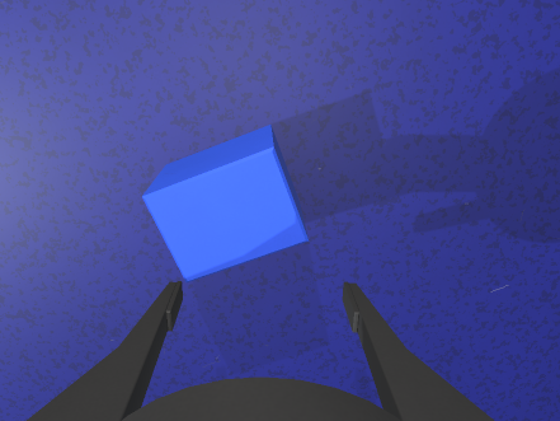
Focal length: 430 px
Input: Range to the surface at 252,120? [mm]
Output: approx. 177 mm
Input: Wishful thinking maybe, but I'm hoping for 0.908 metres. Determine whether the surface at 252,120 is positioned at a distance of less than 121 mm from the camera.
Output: nope
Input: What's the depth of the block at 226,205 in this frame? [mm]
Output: approx. 145 mm
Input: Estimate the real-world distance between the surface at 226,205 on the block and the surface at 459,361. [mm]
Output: approx. 158 mm
